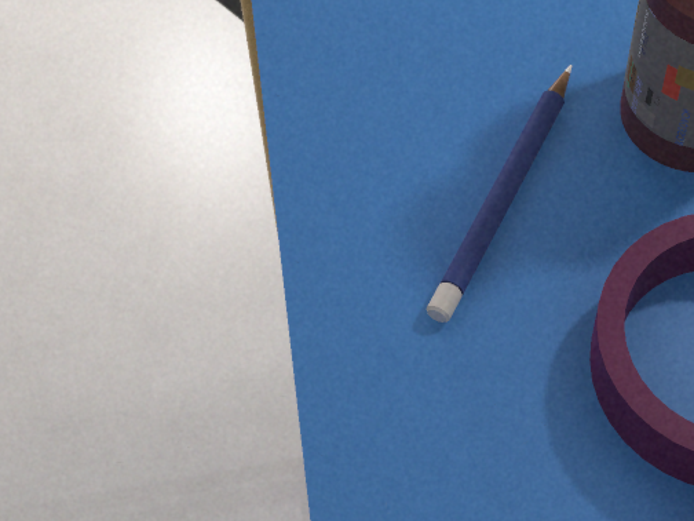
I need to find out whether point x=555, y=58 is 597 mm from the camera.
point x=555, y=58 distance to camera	572 mm
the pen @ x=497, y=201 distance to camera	528 mm
